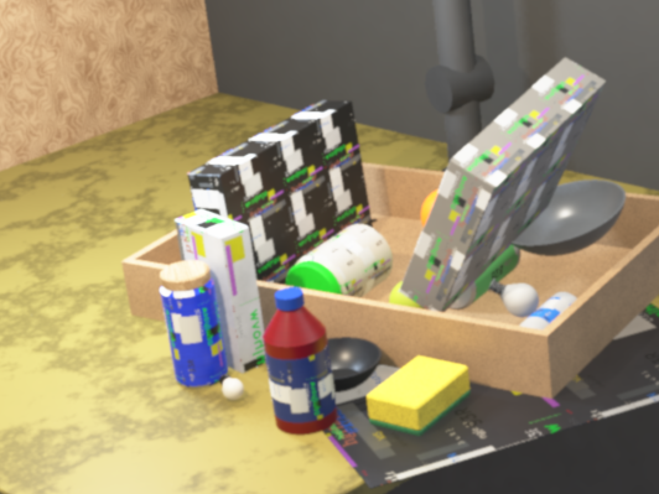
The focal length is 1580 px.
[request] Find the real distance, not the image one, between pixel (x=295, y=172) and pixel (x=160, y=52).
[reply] 3 feet
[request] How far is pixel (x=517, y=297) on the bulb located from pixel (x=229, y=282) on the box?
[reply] 1 foot
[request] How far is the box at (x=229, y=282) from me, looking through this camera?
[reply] 6 feet
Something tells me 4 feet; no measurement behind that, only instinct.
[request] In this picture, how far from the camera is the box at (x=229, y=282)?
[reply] 6 feet
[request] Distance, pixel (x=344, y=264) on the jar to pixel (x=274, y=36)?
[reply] 3 feet
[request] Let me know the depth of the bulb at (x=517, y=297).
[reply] 6 feet
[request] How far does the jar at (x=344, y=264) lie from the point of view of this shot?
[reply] 6 feet
